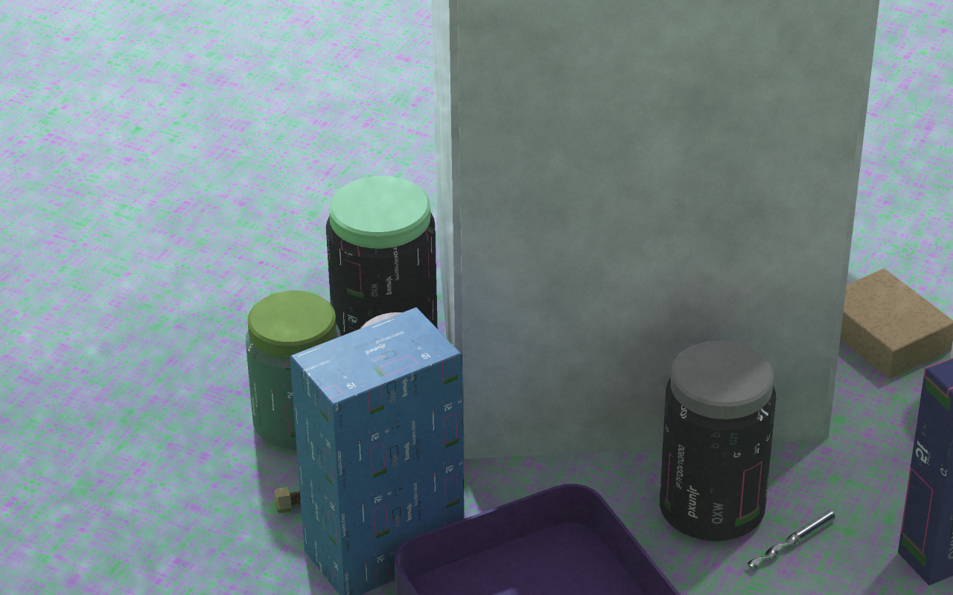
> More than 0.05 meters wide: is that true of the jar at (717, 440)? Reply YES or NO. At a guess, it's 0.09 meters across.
YES
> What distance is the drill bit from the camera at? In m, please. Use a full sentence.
The drill bit has a depth from the camera of 1.59 meters.
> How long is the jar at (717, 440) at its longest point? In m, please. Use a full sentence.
The longest visible dimension of the jar at (717, 440) is 0.14 meters.
